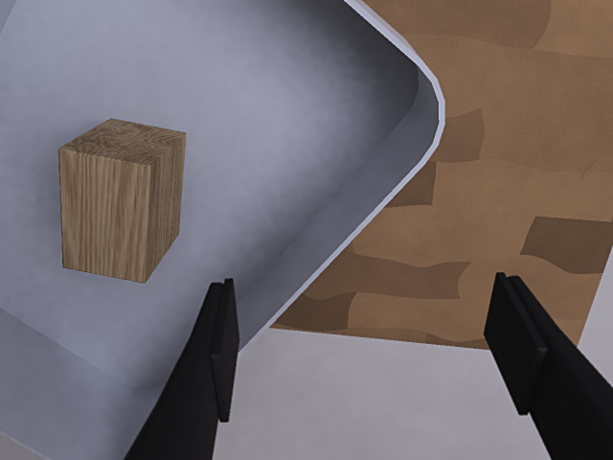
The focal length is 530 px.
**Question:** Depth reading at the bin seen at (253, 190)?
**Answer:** About 321 mm from the camera.

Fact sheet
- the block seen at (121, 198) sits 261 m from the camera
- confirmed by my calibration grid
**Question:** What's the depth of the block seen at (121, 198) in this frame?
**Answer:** I think there's been a mix-up: it looks like 261 mm, not 261 m.

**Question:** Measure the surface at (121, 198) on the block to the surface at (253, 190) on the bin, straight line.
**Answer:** Around 85 mm.

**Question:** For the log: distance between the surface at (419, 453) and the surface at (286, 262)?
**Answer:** They're about 206 mm apart.

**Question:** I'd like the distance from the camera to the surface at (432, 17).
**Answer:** Looks like 274 mm.

